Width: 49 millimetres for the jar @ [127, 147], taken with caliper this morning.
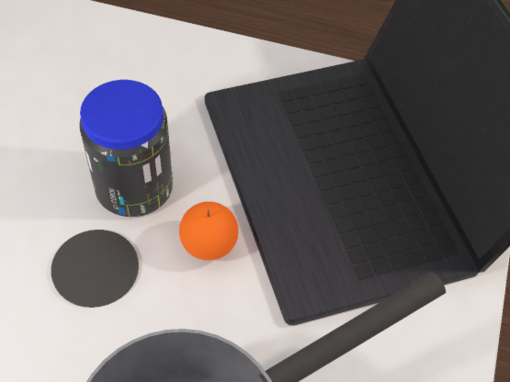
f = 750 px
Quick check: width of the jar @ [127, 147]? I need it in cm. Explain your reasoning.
True span = 4.9 cm (from the question)
So the width is 4.9 cm.
